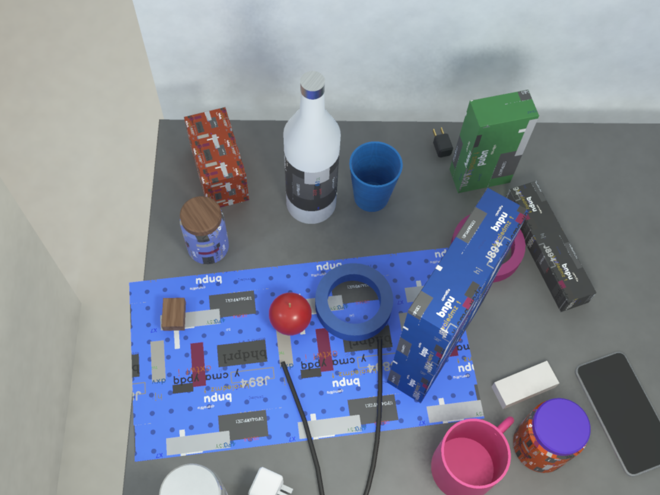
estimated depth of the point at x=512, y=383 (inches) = 45.1
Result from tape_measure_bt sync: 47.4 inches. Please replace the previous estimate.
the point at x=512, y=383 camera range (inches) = 47.4
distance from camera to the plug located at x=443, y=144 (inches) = 54.1
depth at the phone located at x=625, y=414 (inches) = 47.3
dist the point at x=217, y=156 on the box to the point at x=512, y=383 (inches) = 21.7
